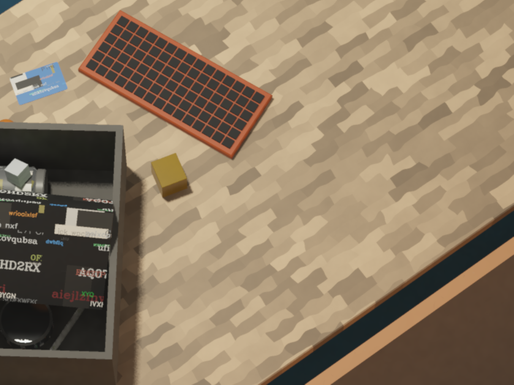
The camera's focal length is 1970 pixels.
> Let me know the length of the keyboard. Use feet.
1 ft
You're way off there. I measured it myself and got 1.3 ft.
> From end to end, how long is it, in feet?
1.3 ft
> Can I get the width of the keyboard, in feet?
0.6 ft
